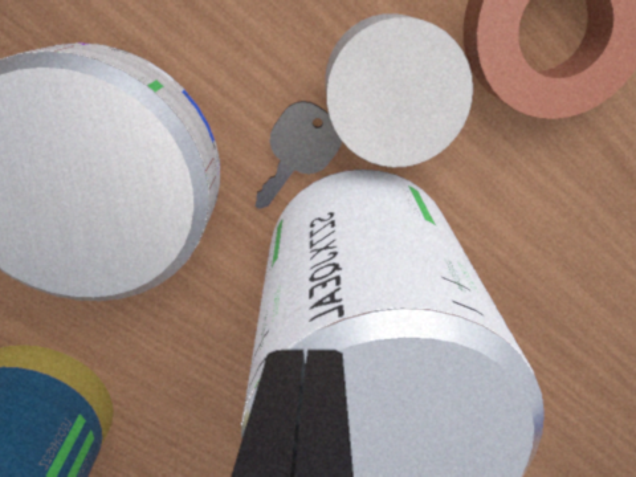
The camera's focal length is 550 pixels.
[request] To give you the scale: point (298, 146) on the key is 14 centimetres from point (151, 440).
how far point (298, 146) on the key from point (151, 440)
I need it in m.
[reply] 0.14 metres
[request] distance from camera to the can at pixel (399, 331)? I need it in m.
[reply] 0.1 metres
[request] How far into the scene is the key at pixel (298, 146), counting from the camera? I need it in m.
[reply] 0.178 metres
